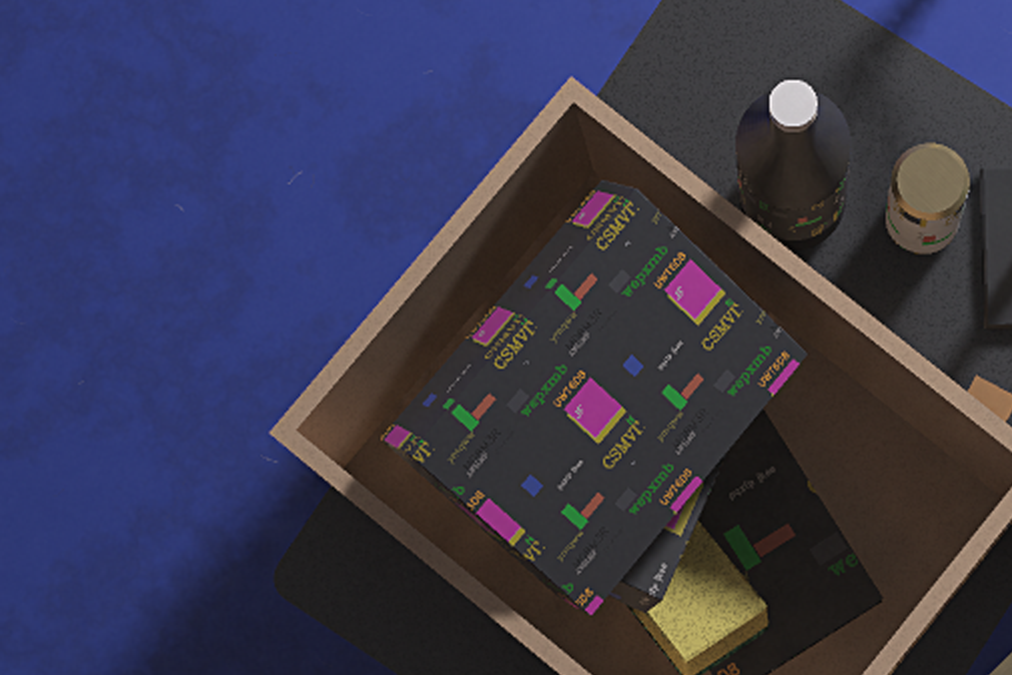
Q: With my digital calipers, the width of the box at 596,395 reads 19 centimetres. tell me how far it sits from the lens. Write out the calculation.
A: Actual size = 19.0 cm (given)
Endpoints: (483, 529), (711, 263)
Apparent size = sqrt((711 - 483)**2 + (529 - 263)**2) = 350 px
Focal length ~ 3190 px
Distance from the camera = focal length * actual size / apparent size = 3190 * 19.0 / 350 = 173.2 cm
